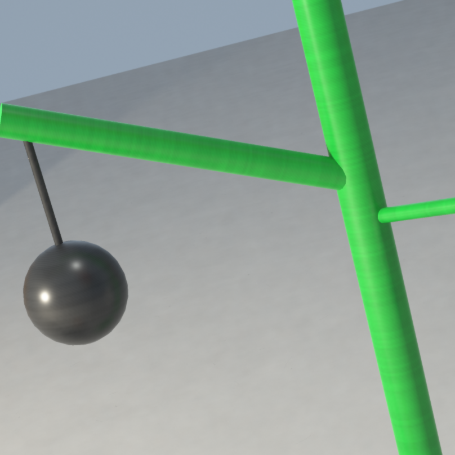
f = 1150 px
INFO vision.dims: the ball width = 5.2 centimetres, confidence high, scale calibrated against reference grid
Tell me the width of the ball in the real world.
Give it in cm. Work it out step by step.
Real span = 5.2 cm (your figure)
Answer: 5.2 cm
